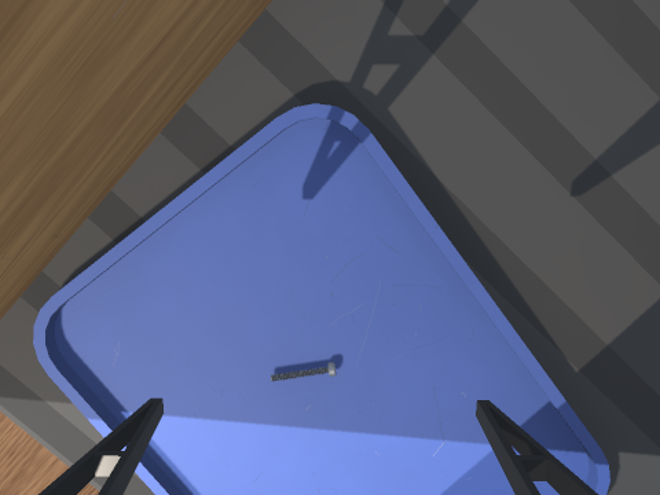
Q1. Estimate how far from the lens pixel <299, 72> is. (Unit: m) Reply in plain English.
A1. 0.204 meters, roughly.

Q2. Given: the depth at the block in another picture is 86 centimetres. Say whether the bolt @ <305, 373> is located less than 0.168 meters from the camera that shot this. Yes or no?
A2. No

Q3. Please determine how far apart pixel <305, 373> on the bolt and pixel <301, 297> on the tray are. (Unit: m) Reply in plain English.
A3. About 0.032 meters apart.

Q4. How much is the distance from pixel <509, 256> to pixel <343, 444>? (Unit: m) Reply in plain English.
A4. I get 0.106 meters.

